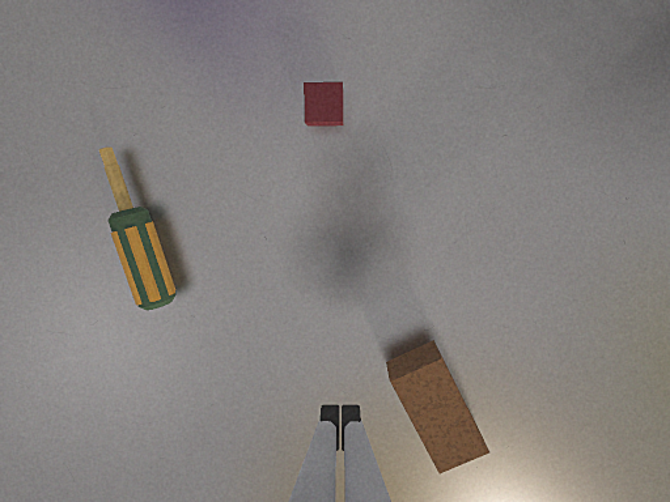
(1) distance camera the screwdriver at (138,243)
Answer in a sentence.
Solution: The camera is 9.3 inches from the screwdriver at (138,243).
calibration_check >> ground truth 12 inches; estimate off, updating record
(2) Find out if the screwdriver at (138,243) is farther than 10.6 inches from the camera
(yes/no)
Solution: Yes.
